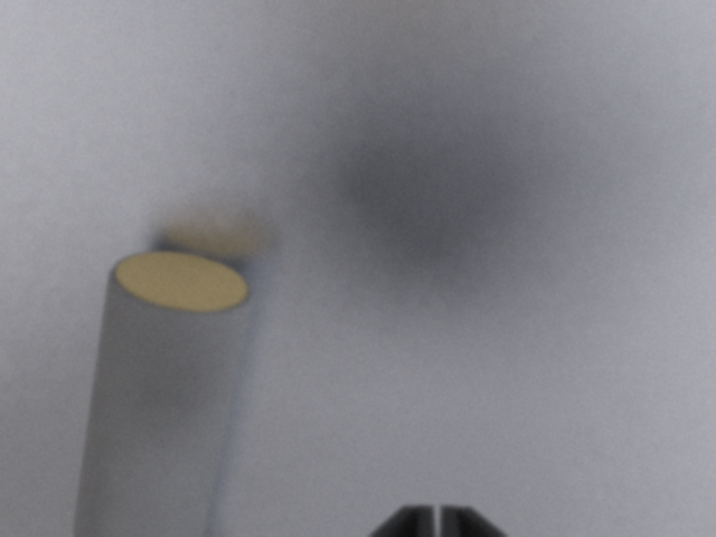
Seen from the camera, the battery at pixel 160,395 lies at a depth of 4.4 inches.
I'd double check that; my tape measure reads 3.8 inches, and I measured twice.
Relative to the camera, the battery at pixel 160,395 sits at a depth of 3.8 inches.
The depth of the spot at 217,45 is 3.9 inches.
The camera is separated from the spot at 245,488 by 4.7 inches.
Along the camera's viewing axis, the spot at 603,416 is 4.4 inches out.
